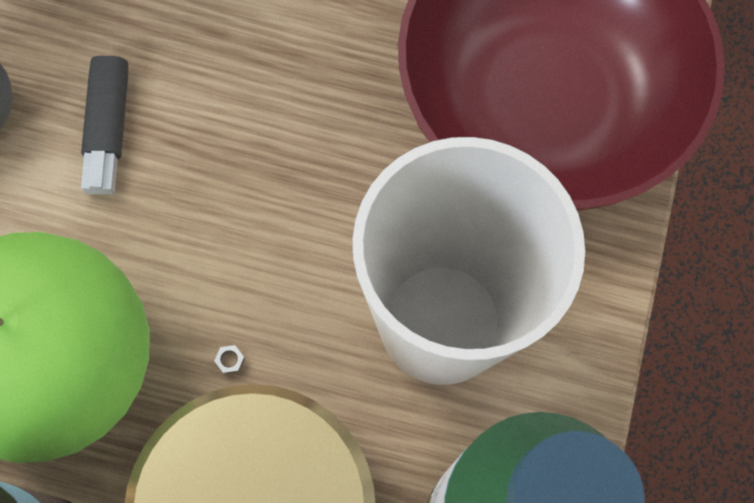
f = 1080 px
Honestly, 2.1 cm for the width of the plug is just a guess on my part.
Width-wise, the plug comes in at 1.5 cm.
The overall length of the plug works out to 5.7 cm.
